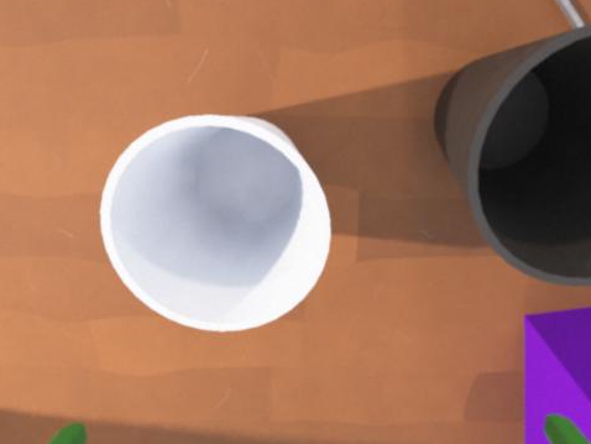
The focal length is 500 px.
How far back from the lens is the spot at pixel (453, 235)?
About 10.4 in
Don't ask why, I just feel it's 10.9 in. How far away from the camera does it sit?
About 10.4 in
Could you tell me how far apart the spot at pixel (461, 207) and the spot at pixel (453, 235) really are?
About 0.6 in
